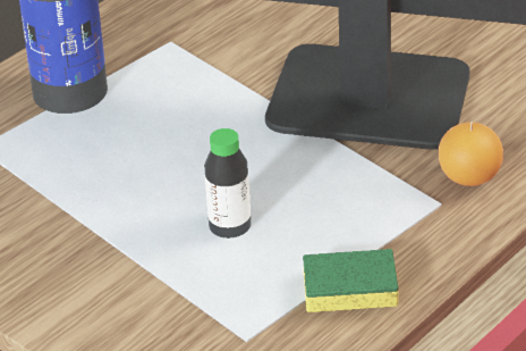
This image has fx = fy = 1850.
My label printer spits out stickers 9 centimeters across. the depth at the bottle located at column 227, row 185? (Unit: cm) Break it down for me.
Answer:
Actual span: about 4.5 cm
Edge pixels: (205, 184), (248, 181)
Span in pixels = sqrt((248 - 205)^2 + (184 - 181)^2) = 43 px
Distance from the camera = focal length * actual span / span in pixels = 1850 * 4.5 / 43 = 193.6 cm
